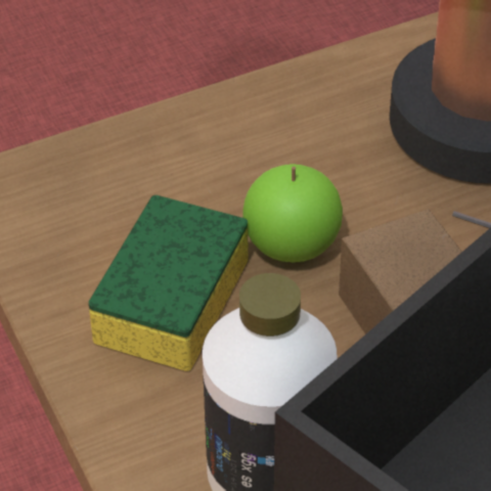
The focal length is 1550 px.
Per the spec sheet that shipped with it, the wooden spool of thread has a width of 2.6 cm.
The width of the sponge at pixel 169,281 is 7 cm.
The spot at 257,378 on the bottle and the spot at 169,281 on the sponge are 15.9 cm apart.
